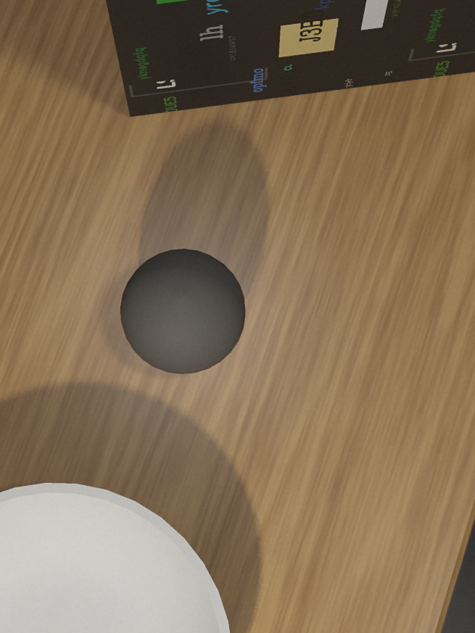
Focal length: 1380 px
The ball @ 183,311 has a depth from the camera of 42 centimeters.
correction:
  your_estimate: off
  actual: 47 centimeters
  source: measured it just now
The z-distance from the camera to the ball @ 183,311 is 47 centimeters.
